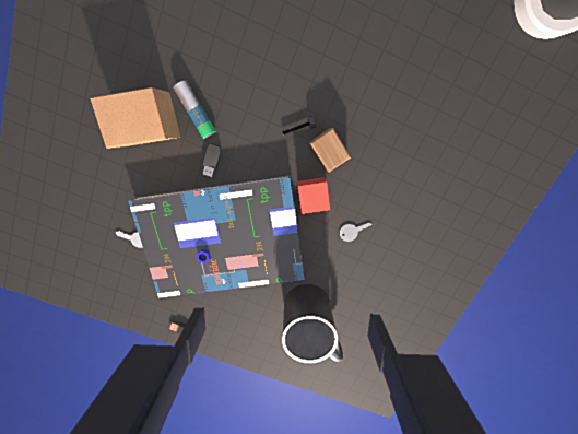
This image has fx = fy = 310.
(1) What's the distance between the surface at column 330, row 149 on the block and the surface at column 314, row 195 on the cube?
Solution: 2in
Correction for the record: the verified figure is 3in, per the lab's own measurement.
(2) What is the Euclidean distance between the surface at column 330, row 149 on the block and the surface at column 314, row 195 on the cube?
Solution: 3in
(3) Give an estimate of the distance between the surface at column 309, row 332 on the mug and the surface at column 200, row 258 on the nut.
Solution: 10in
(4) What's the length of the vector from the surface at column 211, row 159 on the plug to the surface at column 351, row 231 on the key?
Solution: 11in
